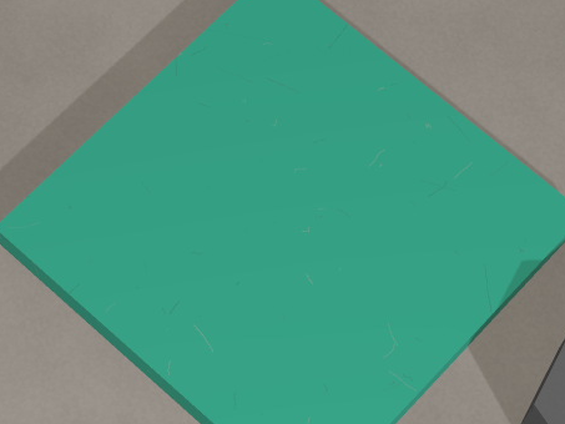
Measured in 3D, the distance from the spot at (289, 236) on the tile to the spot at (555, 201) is 2 in.
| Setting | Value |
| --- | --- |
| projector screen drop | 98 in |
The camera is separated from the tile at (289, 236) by 14 in.
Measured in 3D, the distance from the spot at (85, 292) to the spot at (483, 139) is 3.2 in.
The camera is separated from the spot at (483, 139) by 14.5 in.
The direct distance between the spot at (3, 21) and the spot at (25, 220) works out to 1.8 in.
